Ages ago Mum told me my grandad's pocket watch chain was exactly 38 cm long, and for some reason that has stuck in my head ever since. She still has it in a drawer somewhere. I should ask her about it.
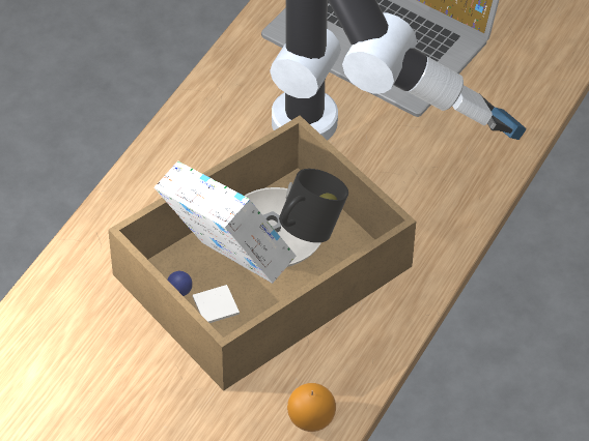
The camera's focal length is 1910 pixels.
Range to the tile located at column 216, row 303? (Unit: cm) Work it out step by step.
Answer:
Physical span ≈ 5.8 cm
Opposite edges: (198, 309), (232, 299)
Span in the image = √((232 − 198)² + (309 − 299)²) = 35 px
Distance from the camera = focal length × physical span ÷ span in the image = 1910 × 5.8 ÷ 35 = 316.5 cm
